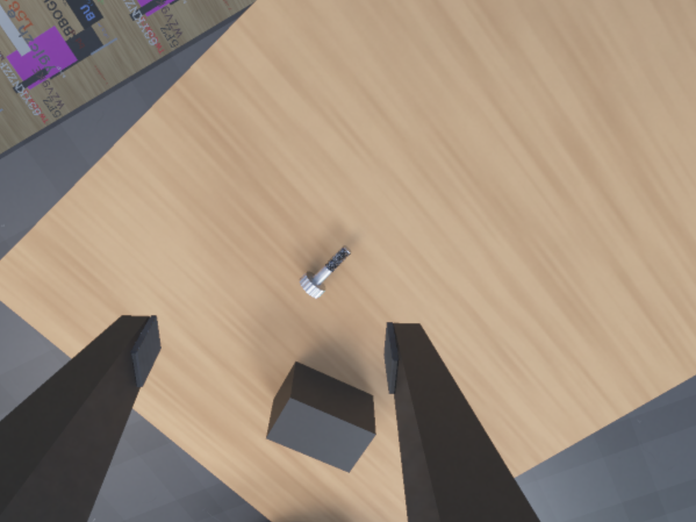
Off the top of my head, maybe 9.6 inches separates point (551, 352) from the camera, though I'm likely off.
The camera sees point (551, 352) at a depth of 10.4 inches.
